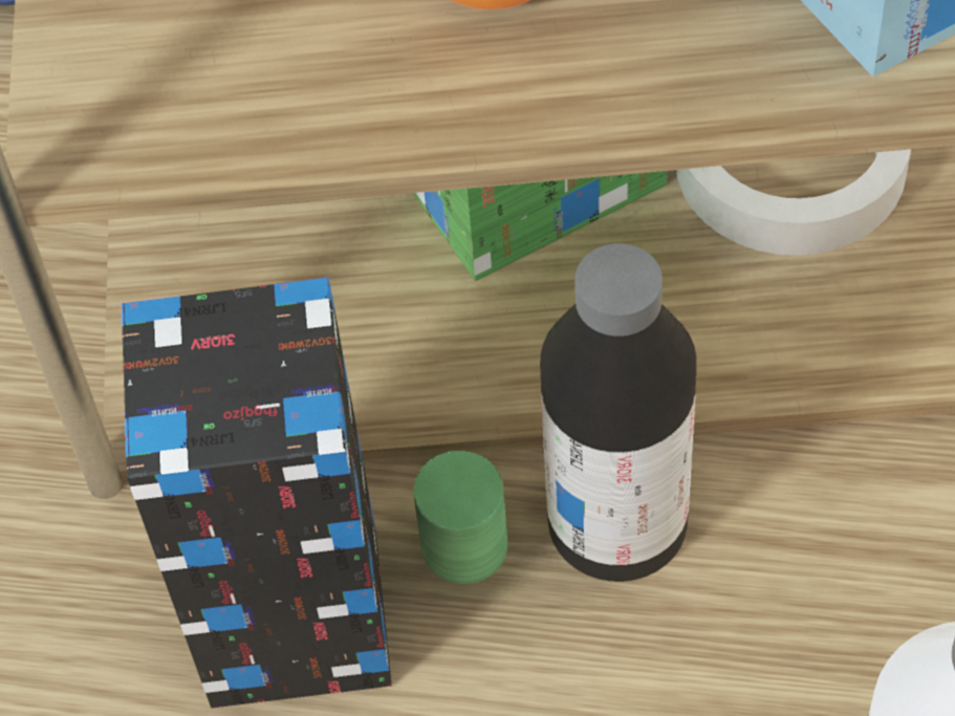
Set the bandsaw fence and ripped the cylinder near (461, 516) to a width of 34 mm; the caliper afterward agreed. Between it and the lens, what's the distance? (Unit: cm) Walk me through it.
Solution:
True span ≈ 3.4 cm (as stated)
Endpoints: (417, 521), (504, 512)
Span in pixels = √((504 − 417)² + (521 − 512)²) = 87 px
Focal length ≈ 2240 px
Distance = focal length × true span / span in pixels = 2240 × 3.4 / 87 = 87.5 cm
